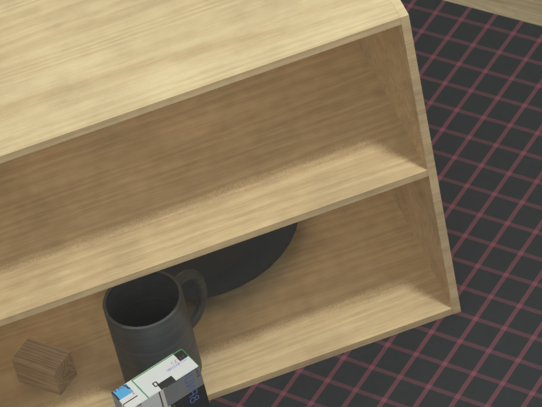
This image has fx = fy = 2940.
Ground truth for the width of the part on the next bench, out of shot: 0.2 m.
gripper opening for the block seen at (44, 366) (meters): 0.04
